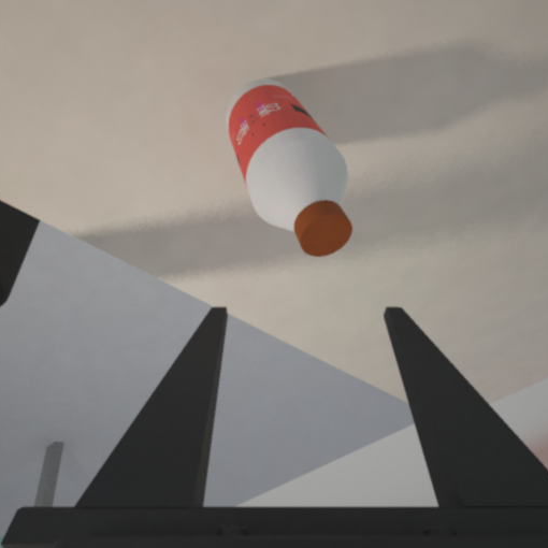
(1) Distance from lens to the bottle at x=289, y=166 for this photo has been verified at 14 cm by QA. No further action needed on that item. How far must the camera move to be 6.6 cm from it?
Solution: Going by the figure you gave, it's 7.4 cm.
